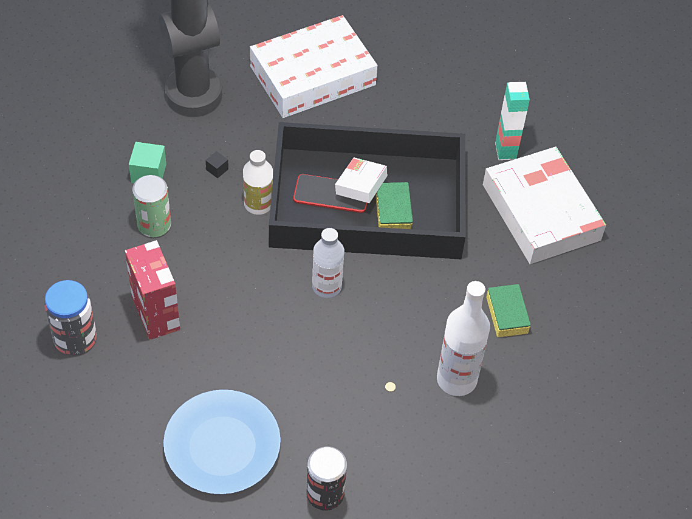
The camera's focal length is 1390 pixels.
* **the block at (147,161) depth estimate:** 2.77 m
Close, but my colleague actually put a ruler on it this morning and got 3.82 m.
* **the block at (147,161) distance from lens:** 3.82 m
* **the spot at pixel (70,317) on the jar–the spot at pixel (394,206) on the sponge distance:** 0.94 m
